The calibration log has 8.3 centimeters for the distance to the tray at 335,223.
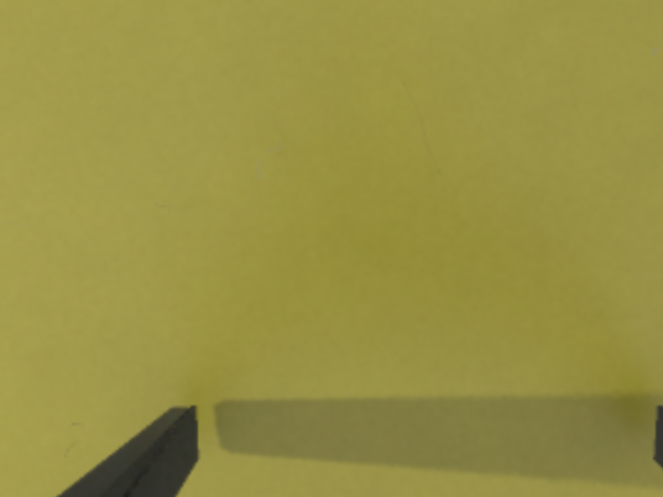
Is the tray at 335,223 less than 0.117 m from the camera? Yes.
